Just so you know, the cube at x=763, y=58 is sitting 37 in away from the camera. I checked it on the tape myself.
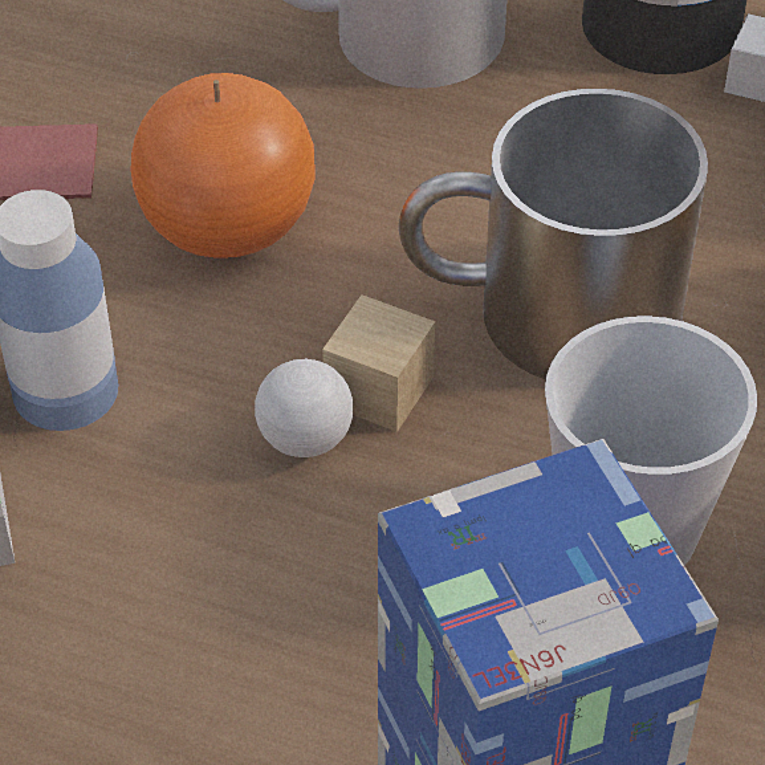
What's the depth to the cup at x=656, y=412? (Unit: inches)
31
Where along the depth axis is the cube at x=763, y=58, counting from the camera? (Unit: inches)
37
